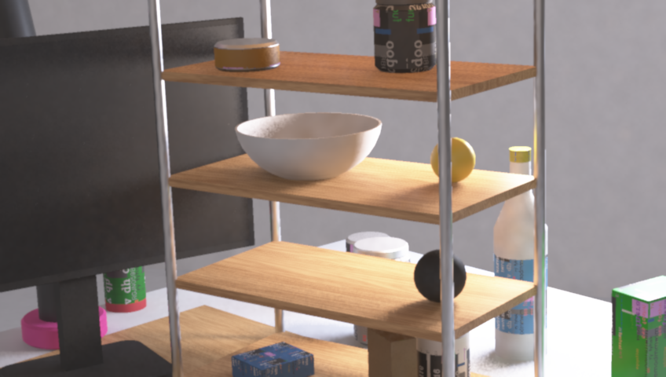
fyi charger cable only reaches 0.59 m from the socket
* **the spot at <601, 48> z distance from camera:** 4.9 m
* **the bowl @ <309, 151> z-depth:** 1.68 m
